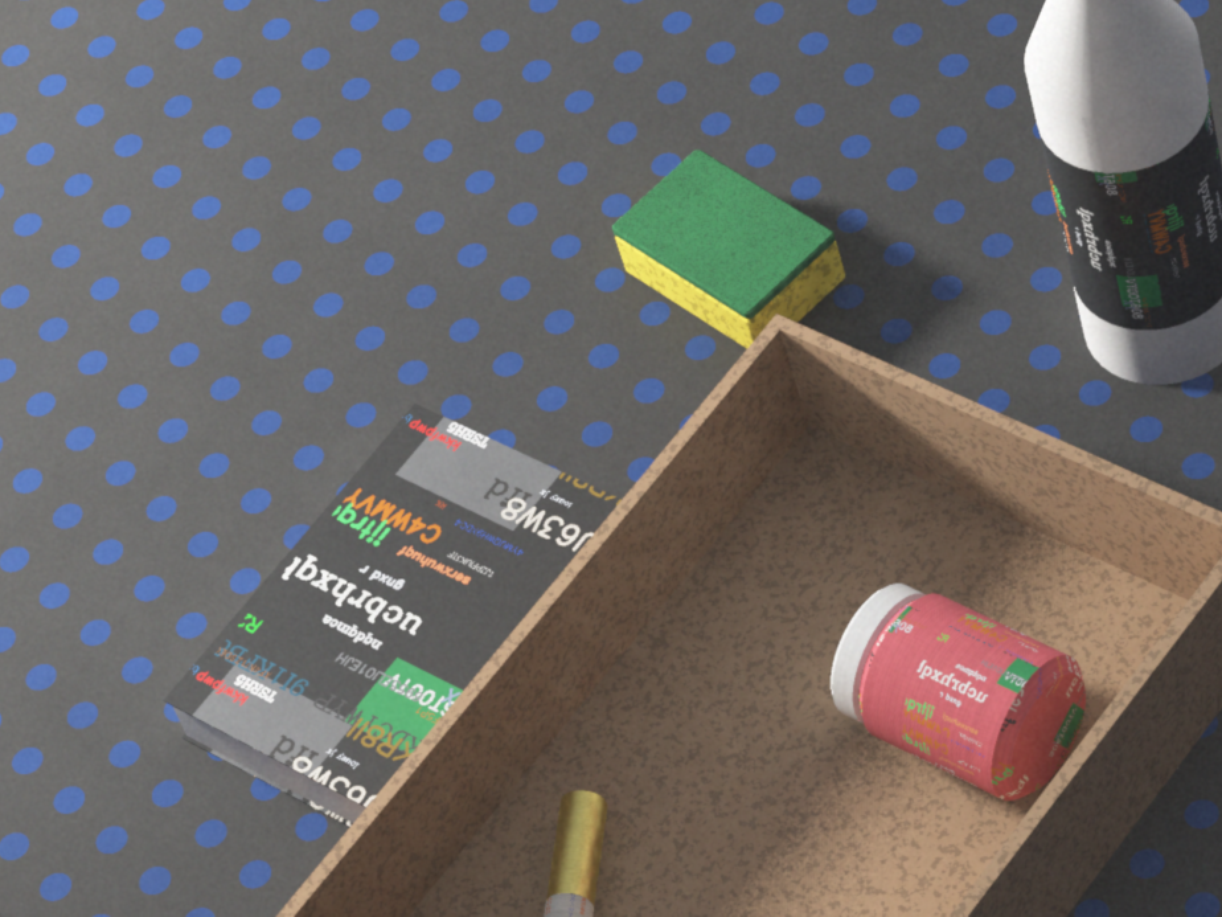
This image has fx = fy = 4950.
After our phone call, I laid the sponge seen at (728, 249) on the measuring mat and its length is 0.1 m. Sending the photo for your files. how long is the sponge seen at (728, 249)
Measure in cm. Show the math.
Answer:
Actual size: about 10.0 cm (as stated)
No estimate is needed, so the answer is 10.0 cm.
